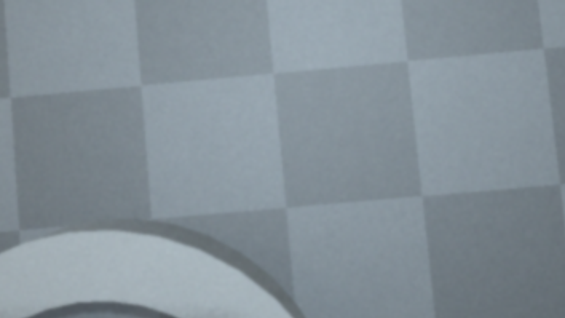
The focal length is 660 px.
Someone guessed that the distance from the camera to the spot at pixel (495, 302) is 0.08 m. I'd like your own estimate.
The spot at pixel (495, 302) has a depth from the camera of 0.16 m.
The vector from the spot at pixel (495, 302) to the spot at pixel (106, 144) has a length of 0.1 m.
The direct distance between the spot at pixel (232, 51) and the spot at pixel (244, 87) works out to 0.01 m.
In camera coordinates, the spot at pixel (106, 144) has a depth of 0.16 m.
